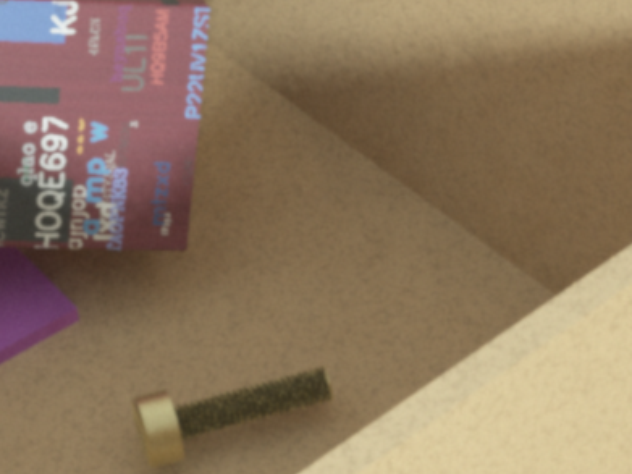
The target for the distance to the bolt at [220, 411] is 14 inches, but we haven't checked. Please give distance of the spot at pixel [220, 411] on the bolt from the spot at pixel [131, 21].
4.9 inches

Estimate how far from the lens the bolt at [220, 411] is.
41 inches

